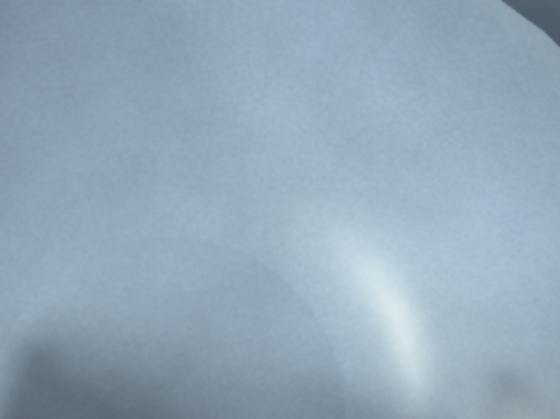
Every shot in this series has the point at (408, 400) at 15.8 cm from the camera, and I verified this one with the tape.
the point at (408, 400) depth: 15.8 cm
